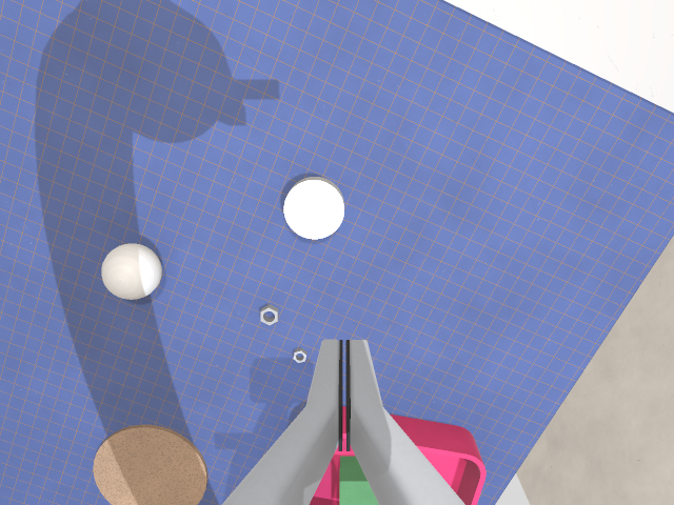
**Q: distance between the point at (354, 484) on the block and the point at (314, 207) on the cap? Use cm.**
around 22 cm

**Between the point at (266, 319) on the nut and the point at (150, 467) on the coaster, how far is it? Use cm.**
around 17.3 cm

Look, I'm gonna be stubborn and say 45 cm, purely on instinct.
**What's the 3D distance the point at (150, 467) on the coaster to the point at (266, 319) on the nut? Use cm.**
around 17.3 cm

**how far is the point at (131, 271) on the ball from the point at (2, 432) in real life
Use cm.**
around 21.6 cm

